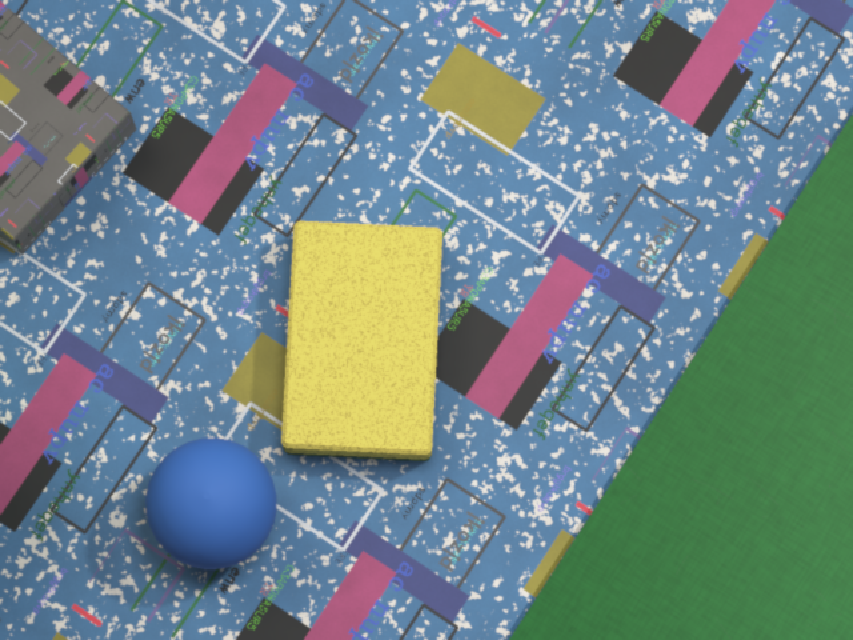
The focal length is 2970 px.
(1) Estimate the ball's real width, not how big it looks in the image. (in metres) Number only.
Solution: 0.06
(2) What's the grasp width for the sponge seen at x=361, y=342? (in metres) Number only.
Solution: 0.07
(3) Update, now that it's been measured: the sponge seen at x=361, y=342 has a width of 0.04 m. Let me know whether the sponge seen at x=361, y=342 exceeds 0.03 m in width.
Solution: yes
